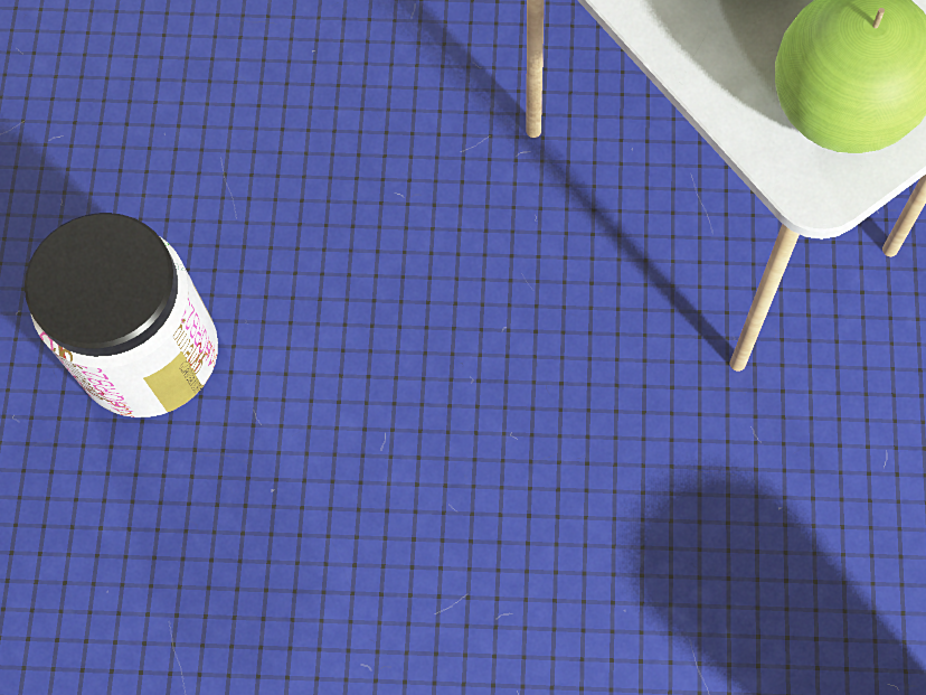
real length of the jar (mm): 117
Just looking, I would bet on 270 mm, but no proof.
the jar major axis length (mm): 117
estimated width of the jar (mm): 79
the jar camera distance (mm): 712
